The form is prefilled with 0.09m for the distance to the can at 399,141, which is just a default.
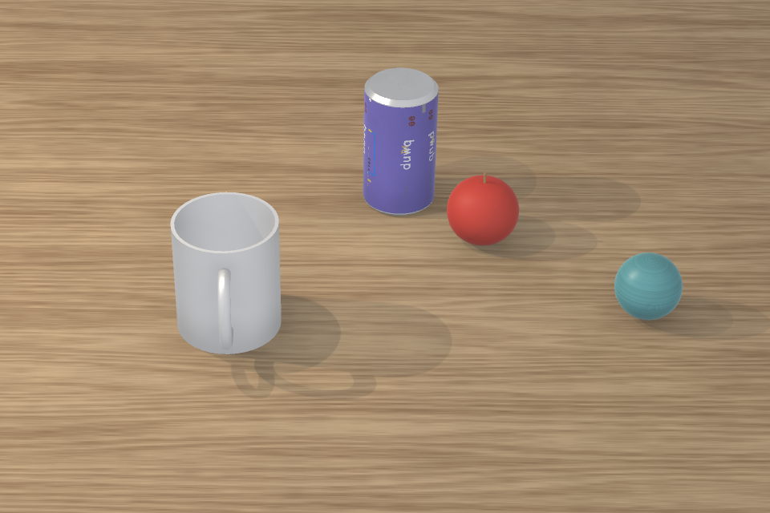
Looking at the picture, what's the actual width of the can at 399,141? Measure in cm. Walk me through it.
Depth ≈ 150.7 cm
Endpoints: (363, 141), (435, 142)
Size in pixels = √((435 - 363)² + (142 - 141)²) = 72 px
Focal length ≈ 1680 px
Physical size = depth × size in pixels / focal length = 150.7 × 72 / 1680 = 6.5 cm
